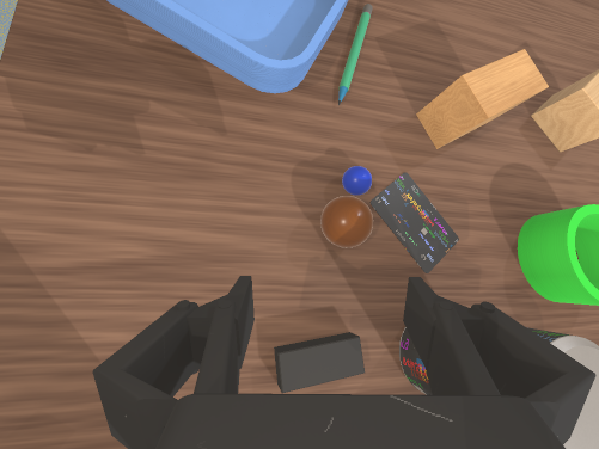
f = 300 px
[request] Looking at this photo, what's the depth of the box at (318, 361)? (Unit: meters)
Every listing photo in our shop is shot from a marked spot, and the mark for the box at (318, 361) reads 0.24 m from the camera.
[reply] 0.24
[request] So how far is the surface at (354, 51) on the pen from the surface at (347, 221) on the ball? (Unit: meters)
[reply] 0.203
